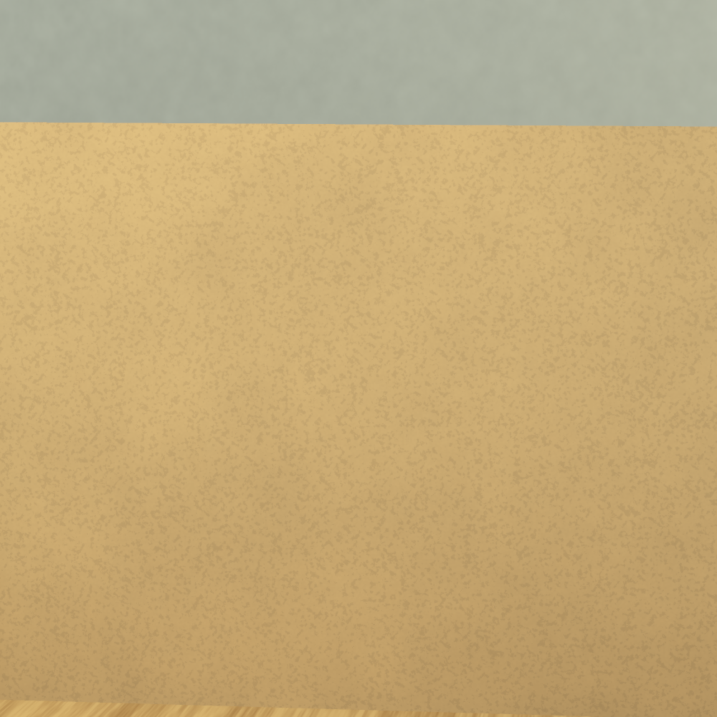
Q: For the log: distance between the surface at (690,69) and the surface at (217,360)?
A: I'd say 303.4 cm.
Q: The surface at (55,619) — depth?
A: Roughly 58.4 cm.
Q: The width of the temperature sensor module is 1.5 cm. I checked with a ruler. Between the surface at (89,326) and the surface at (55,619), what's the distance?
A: 8.7 cm
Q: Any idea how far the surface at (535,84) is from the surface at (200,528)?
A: roughly 316.4 cm
